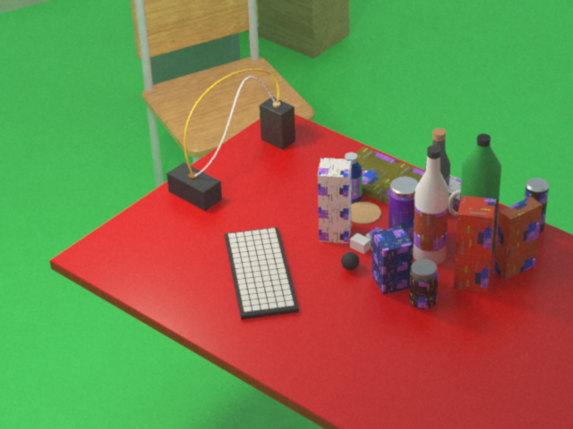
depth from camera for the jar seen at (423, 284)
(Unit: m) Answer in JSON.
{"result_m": 2.93}

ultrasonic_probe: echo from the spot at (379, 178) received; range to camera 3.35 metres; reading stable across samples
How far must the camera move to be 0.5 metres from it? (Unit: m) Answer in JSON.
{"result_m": 2.85}

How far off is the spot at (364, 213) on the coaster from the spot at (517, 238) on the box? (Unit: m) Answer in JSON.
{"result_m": 0.42}

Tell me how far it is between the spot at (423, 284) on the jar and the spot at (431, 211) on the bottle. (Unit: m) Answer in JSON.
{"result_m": 0.18}

